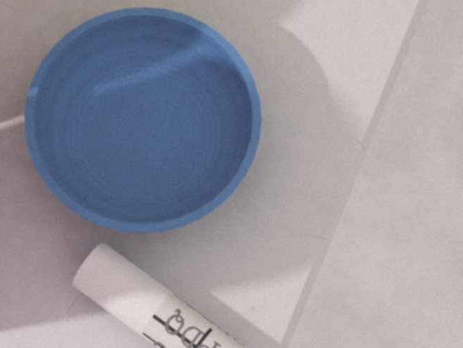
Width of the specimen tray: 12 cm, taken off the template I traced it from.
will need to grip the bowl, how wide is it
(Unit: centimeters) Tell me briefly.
Width-wise, the bowl comes in at 8.2 cm.
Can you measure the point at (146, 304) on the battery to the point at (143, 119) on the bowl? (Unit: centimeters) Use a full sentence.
In the real scene, the point at (146, 304) on the battery and the point at (143, 119) on the bowl are separated by 7.3 cm, point to point.
